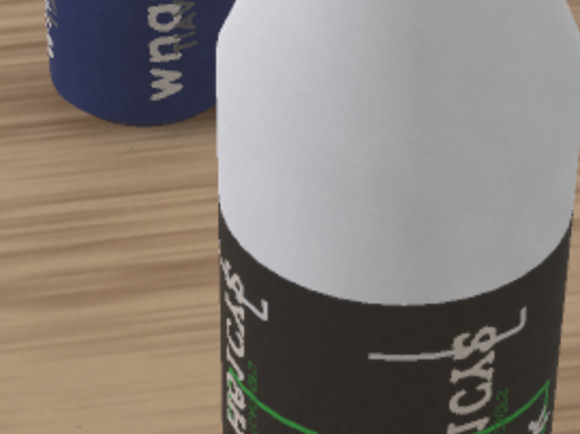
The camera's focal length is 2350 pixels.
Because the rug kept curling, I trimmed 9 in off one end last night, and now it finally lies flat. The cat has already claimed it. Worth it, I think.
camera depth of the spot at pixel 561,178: 19 in
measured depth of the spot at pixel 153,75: 30 in
